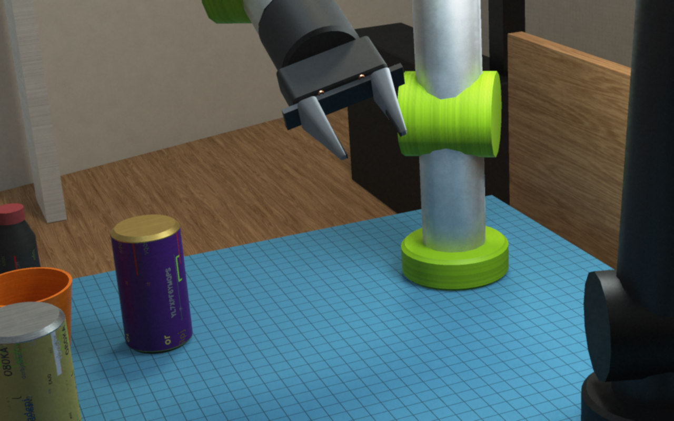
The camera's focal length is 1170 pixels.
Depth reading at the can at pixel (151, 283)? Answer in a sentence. I'd say 1.096 m.
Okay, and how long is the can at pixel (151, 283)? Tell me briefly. 0.134 m end to end.
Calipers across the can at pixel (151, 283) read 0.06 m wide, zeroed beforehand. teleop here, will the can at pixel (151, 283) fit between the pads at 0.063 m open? yes
